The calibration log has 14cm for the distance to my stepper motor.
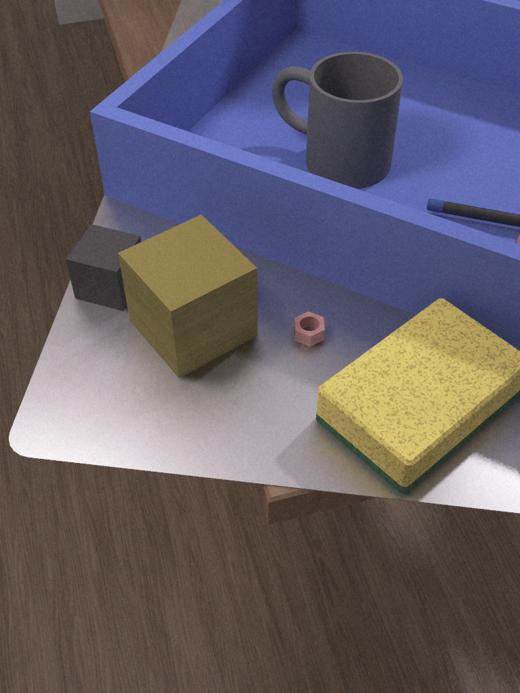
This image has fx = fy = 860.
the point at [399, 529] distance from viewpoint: 127cm
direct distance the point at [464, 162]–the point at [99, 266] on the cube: 31cm
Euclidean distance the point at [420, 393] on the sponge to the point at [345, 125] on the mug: 23cm
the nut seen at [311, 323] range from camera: 57cm
